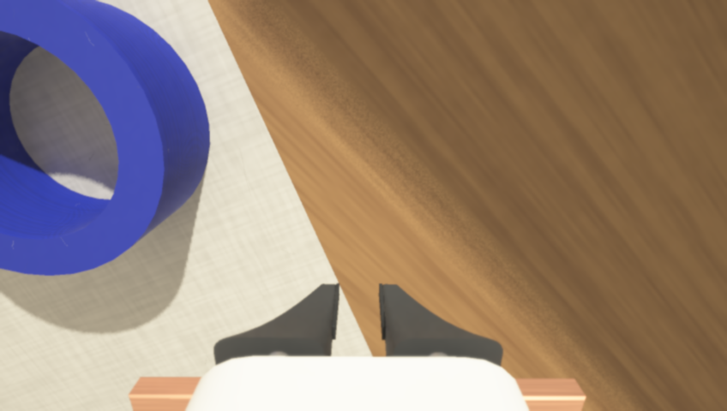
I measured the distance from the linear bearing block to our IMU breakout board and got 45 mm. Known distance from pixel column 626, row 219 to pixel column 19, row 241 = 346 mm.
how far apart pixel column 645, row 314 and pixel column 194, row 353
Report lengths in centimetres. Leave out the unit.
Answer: 33
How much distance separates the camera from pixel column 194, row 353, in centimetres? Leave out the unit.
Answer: 28.4
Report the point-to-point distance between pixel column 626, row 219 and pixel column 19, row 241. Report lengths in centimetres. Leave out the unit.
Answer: 34.6
